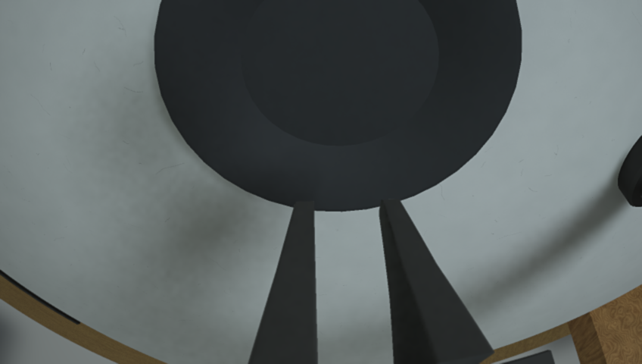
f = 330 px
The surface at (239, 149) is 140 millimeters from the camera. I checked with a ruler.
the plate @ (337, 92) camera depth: 130 millimeters
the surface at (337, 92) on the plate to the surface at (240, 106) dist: 41 millimeters
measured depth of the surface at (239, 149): 140 millimeters
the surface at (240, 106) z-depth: 131 millimeters
